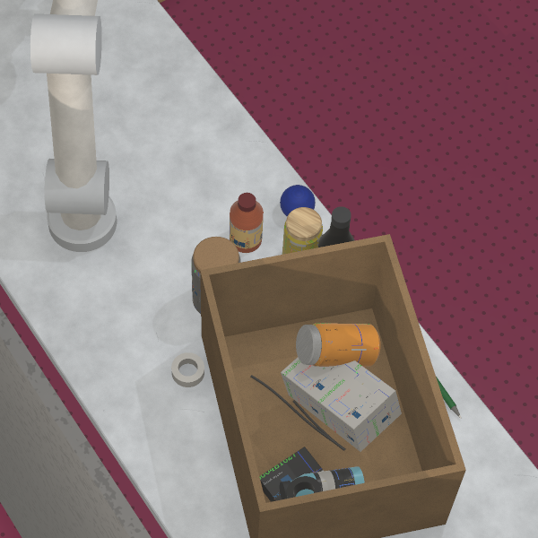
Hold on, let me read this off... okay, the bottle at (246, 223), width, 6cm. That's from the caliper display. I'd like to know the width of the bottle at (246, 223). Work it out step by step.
Physical size ≈ 6.0 cm (given)
Answer: 6.0 cm
